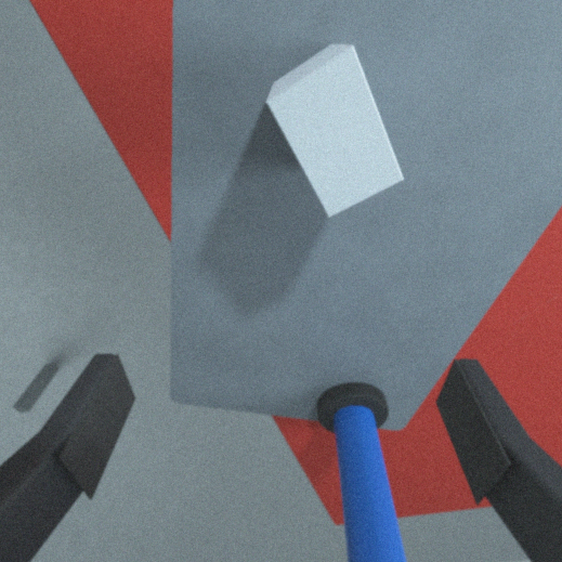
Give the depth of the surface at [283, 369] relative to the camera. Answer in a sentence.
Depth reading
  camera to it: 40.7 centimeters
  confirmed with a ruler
Relative to the camera, the surface at [283, 369] sits at a depth of 40.7 centimeters.
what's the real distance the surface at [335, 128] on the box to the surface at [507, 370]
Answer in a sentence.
The distance from the surface at [335, 128] on the box to the surface at [507, 370] is 38.6 centimeters.
